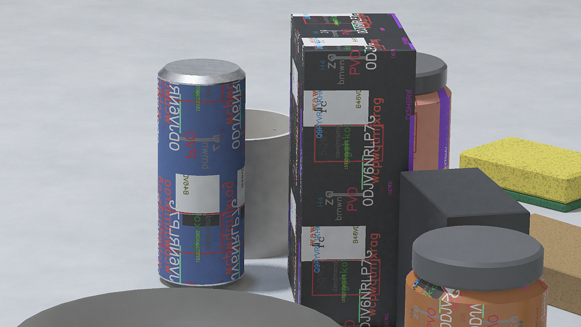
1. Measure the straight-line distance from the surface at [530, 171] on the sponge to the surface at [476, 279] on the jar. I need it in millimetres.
459 mm
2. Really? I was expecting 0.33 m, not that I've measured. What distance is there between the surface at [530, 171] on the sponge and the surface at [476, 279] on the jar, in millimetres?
459 mm
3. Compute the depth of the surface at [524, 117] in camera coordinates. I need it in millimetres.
1831 mm
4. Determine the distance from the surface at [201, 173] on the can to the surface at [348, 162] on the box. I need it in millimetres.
108 mm
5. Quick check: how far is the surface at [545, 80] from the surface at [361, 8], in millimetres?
318 mm
